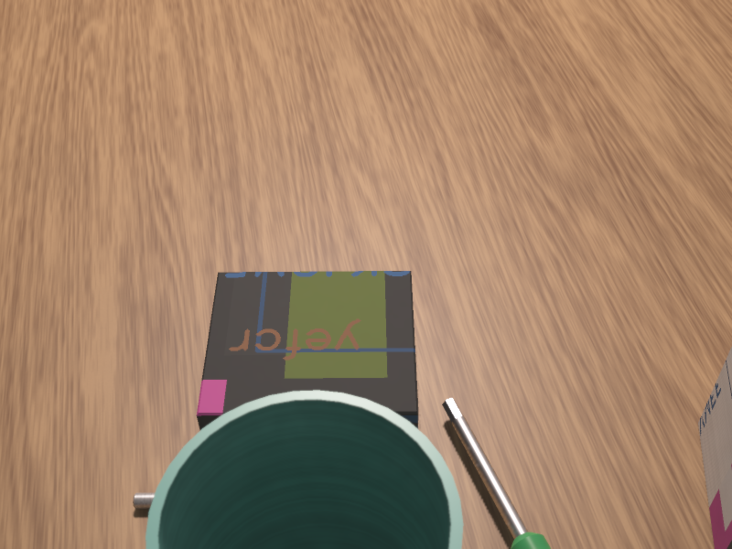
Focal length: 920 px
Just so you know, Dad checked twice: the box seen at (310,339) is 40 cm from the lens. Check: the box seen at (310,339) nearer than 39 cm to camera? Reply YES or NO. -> NO.
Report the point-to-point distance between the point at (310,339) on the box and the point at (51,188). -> Straight-line distance, the point at (310,339) on the box to the point at (51,188): 20.6 cm.
